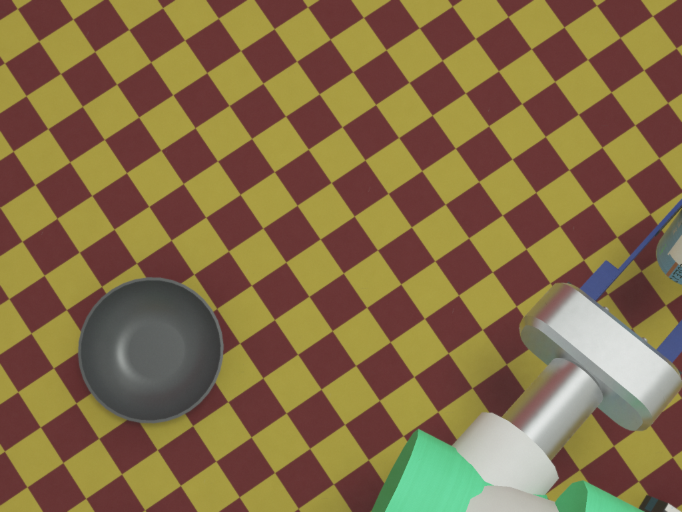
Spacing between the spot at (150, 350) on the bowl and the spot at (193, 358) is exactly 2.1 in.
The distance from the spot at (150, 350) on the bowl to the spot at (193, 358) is 2.1 in.
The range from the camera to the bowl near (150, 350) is 48.7 in.
